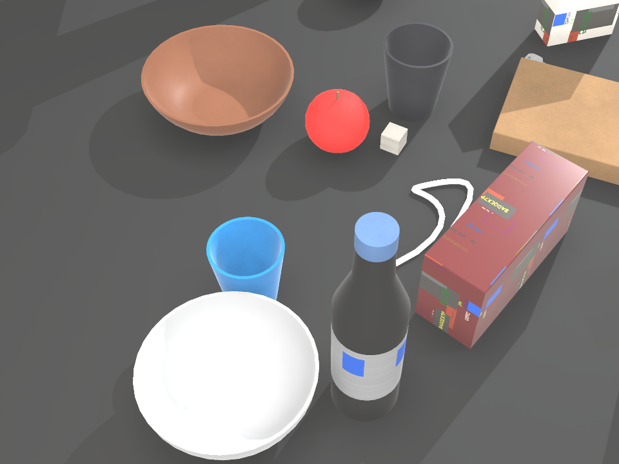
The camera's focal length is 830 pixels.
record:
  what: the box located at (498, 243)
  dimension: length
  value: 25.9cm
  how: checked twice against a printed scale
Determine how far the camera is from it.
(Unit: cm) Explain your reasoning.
True span ≈ 25.9 cm, as given
Edges: (430, 322), (565, 159)
Span in pixels = sqrt((565 - 430)^2 + (322 - 159)^2) = 212 px
Distance from the camera = focal length * true span / span in pixels = 830 * 25.9 / 212 = 101.4 cm
